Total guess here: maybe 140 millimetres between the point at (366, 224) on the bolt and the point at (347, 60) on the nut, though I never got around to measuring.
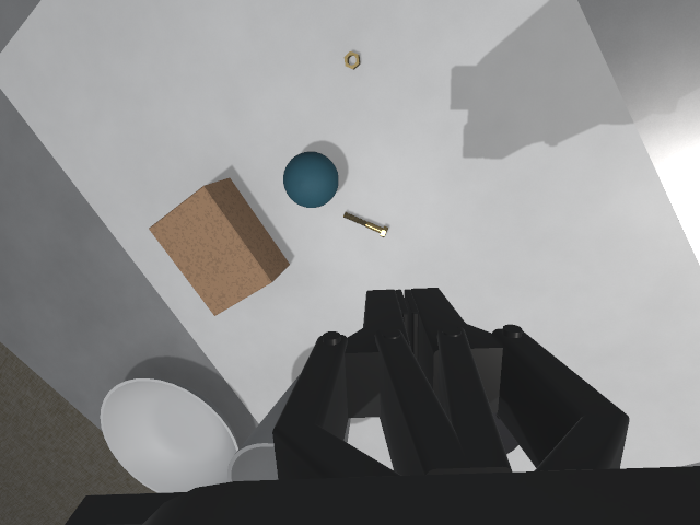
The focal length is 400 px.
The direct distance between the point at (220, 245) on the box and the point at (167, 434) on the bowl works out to 268 millimetres.
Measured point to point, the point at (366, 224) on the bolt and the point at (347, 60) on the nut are 114 millimetres apart.
